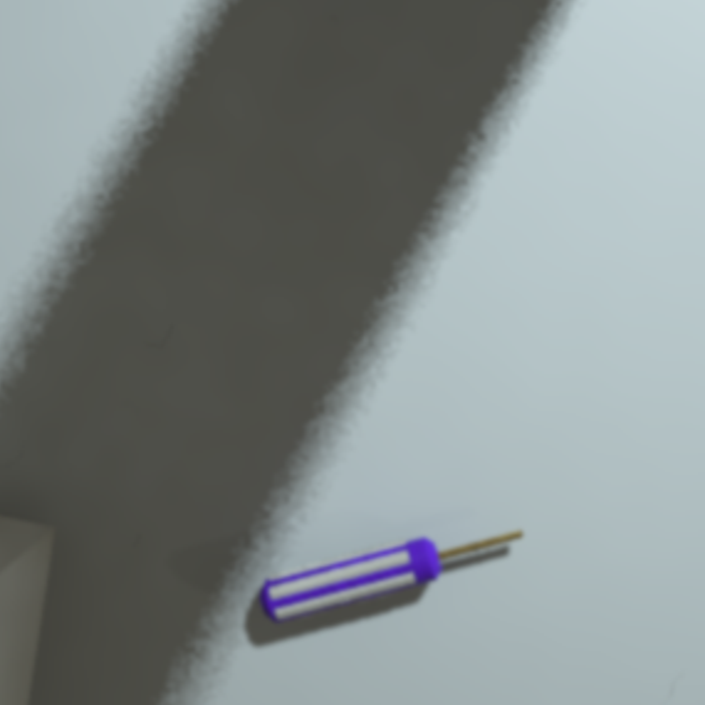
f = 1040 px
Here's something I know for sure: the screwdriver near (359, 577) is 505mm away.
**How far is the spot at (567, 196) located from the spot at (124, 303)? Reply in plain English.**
It comes to 219mm.

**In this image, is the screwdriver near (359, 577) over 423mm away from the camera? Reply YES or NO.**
YES.

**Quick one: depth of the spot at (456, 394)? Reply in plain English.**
Depth: 516mm.

